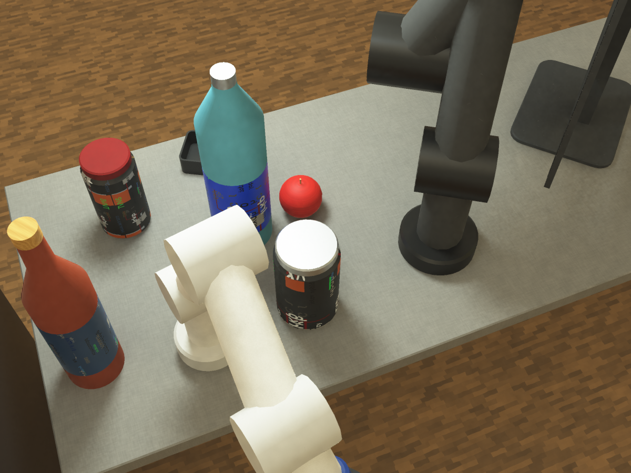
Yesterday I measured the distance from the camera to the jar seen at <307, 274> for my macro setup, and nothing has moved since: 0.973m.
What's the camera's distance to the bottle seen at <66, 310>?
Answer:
Depth: 0.876m.
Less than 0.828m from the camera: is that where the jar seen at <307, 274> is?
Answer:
no
